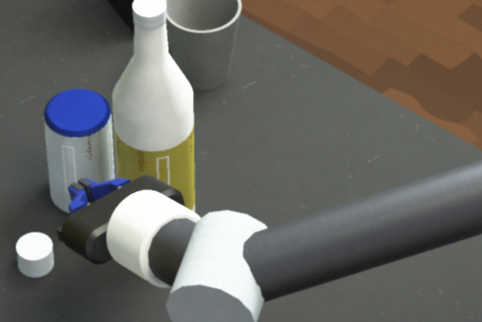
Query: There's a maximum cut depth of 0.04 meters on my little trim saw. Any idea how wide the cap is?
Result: 0.03 meters
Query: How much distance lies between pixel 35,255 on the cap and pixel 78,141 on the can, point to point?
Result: 0.12 meters
